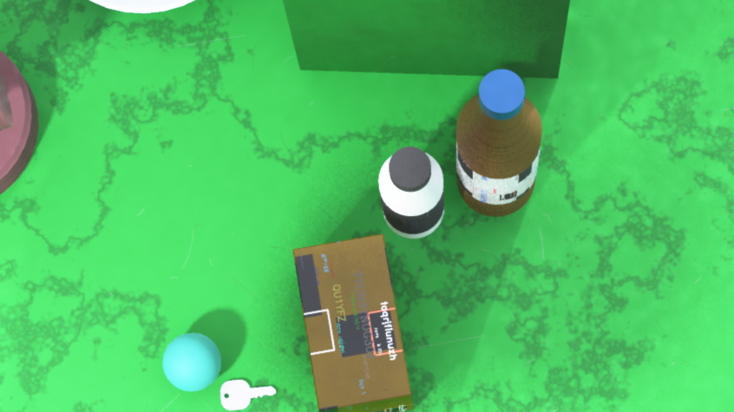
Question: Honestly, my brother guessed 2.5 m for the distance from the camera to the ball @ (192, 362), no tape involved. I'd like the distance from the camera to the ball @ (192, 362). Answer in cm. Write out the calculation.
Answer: Actual size ≈ 4.2 cm
Opposite edges: (171, 341), (212, 382)
Apparent size = √((212 - 171)² + (382 - 341)²) = 58 px
Focal length ≈ 2040 px
Depth = focal length · actual size / apparent size = 2040 · 4.2 / 58 = 147.7 cm
